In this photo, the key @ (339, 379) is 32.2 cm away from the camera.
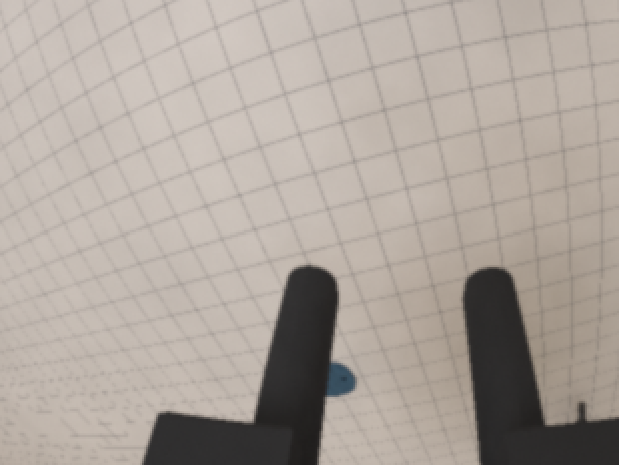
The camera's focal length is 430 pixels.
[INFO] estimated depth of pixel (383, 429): 35.8 cm
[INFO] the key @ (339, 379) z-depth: 32.2 cm
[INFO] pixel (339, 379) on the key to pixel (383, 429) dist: 8.4 cm
